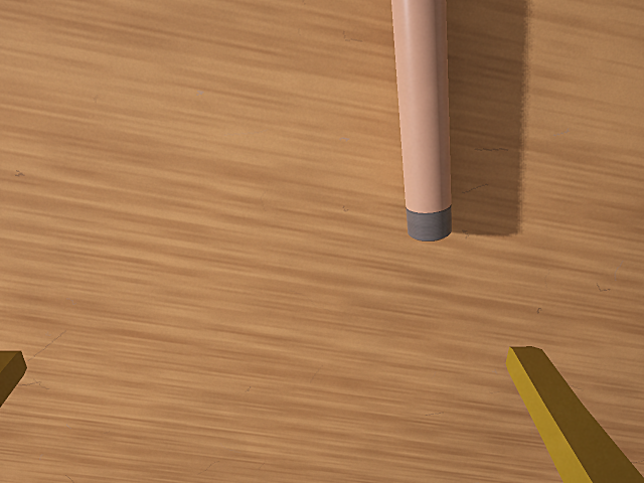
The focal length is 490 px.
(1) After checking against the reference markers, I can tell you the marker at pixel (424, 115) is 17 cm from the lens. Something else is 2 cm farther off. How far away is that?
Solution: 19 cm
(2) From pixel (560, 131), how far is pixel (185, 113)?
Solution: 14.5 cm
